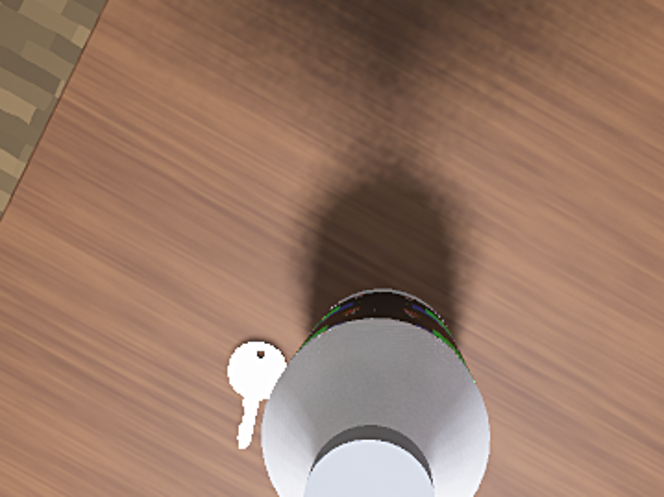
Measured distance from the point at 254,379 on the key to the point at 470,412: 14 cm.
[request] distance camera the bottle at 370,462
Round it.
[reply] 16 cm
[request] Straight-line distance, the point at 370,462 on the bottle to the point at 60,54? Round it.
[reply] 110 cm
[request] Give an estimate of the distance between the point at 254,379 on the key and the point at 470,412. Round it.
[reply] 14 cm
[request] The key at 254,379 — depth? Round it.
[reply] 32 cm
